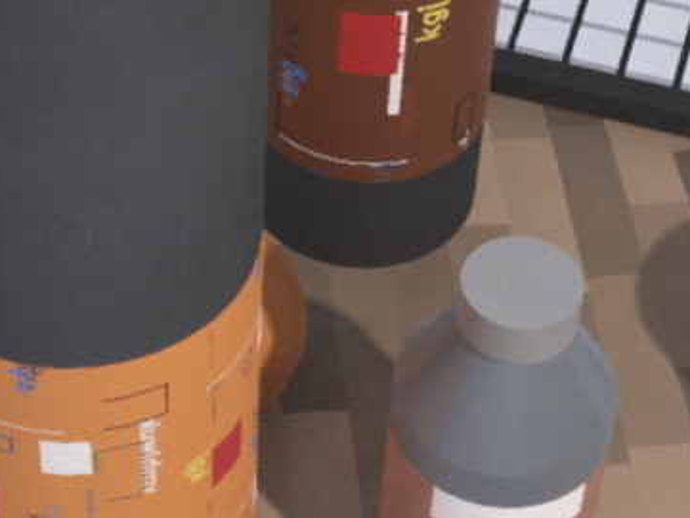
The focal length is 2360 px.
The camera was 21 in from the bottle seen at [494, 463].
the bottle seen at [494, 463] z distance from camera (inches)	21
